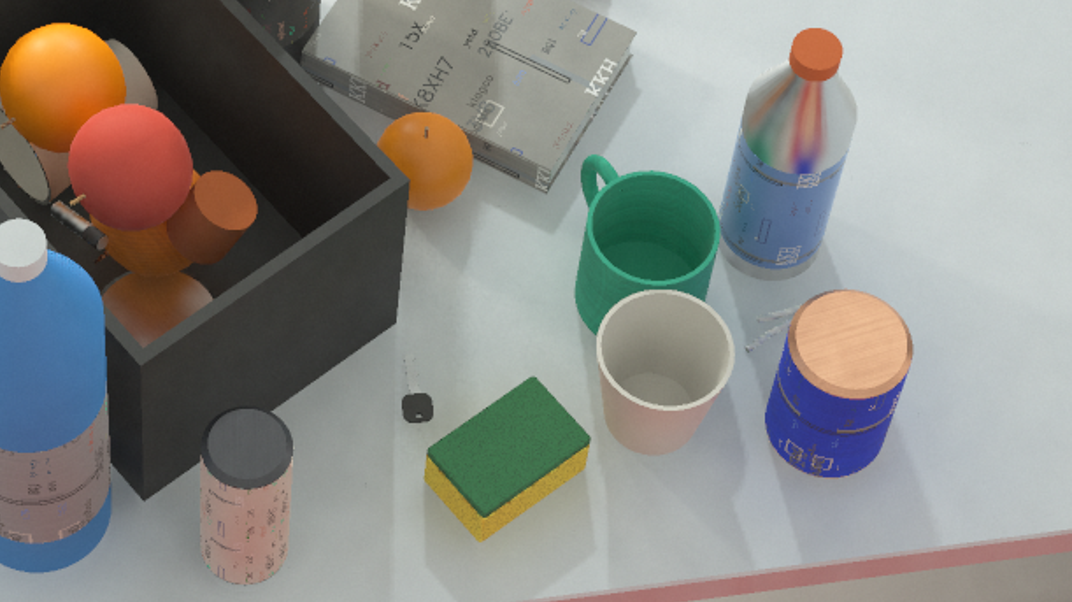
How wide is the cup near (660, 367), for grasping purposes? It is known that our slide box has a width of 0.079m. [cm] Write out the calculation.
Depth ≈ 213.7 cm
Edges: (599, 372), (730, 372)
Apparent span = 730 − 599 = 131 px
Focal length ≈ 3500 px
Actual span = depth × apparent span / focal length = 213.7 × 131 / 3500 = 8.0 cm
